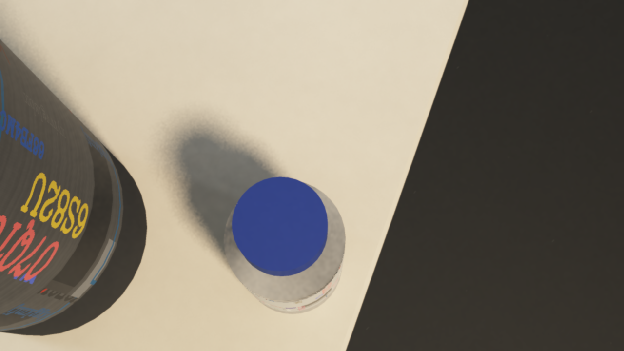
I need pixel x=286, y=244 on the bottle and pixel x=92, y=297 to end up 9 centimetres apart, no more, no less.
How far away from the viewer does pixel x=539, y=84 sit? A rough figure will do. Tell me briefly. Close to 119 centimetres.
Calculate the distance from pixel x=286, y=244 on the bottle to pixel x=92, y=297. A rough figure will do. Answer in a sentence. It's about 10 centimetres.
